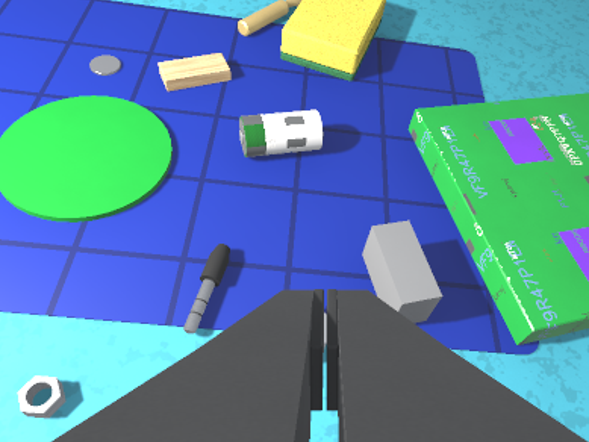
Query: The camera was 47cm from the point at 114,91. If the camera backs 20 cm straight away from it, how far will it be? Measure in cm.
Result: 67
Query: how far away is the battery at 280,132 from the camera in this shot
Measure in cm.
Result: 41.5
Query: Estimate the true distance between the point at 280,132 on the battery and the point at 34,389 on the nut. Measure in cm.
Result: 24.9
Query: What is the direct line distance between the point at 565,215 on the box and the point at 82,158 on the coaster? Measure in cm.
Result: 38.9
